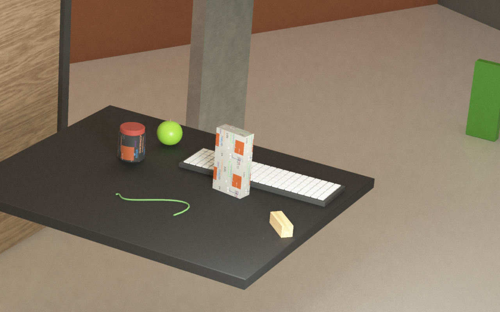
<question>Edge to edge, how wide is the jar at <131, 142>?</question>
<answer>Roughly 0.2 ft.</answer>
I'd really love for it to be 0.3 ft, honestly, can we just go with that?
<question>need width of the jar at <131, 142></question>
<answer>Roughly 0.2 ft.</answer>
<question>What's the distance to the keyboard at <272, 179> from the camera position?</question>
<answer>Roughly 13.7 ft.</answer>
